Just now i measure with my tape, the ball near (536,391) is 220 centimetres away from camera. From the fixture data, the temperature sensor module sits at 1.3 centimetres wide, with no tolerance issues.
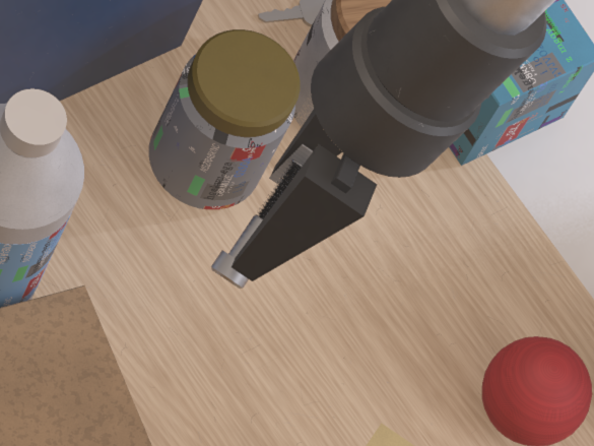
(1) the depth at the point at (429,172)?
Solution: The depth is 231 centimetres.
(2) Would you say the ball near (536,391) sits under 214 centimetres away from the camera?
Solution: no
